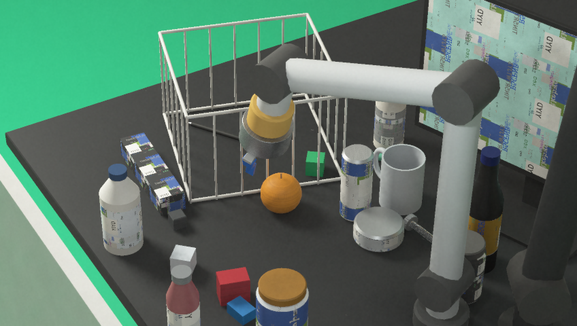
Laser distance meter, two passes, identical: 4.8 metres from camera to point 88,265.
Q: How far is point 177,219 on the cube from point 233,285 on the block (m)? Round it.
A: about 0.3 metres
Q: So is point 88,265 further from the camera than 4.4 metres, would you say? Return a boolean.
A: true
